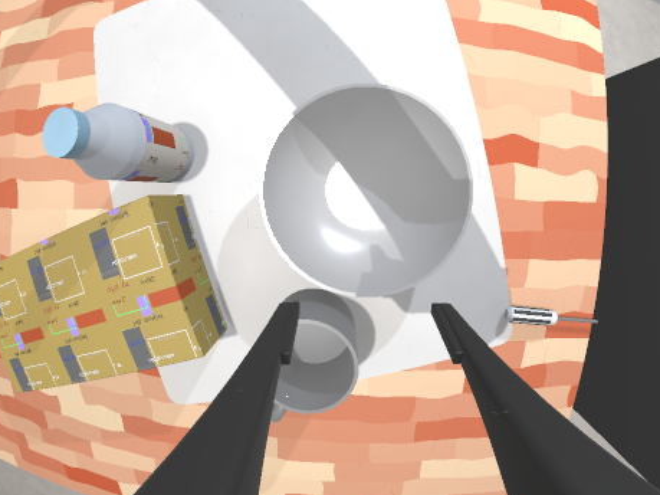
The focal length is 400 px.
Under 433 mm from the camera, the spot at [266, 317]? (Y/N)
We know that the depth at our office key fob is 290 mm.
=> Y
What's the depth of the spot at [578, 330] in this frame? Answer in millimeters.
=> Around 362 mm
